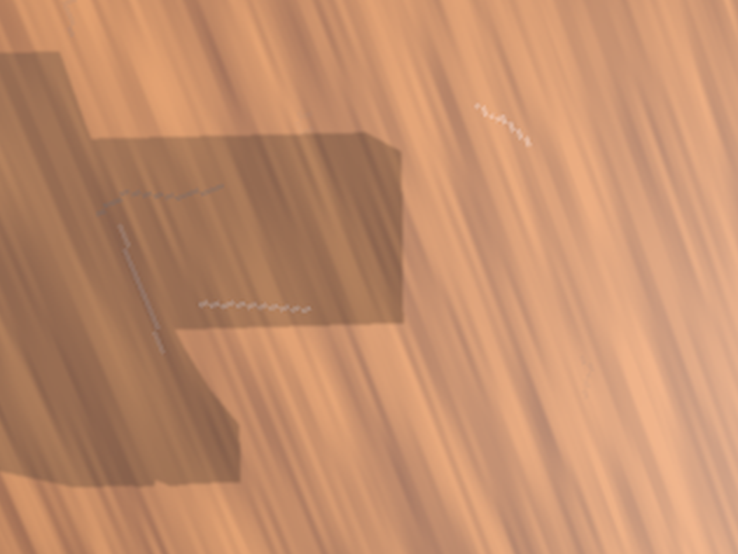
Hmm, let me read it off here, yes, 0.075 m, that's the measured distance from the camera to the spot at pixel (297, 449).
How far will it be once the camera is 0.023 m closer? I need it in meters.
0.052 m
